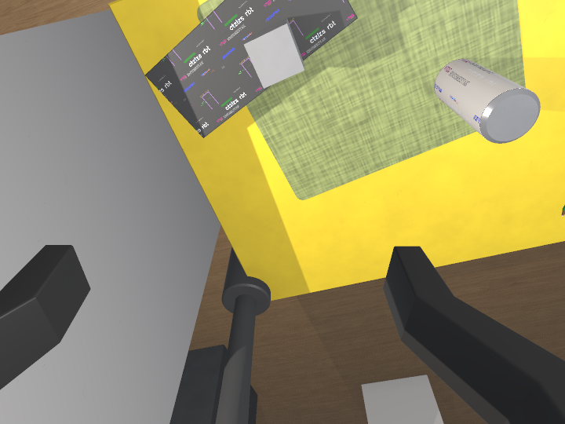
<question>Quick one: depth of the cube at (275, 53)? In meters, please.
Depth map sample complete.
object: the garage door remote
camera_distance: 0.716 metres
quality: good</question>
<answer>0.33</answer>
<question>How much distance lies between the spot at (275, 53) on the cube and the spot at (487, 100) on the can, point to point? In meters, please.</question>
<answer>0.203</answer>
